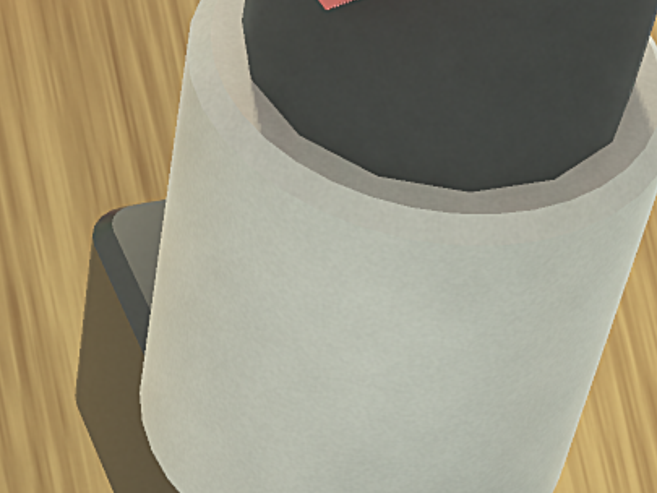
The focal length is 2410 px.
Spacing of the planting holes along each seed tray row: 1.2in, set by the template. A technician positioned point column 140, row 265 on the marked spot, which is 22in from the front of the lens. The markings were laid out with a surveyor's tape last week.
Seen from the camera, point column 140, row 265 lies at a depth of 22in.
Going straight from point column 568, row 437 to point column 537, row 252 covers 3.1in.
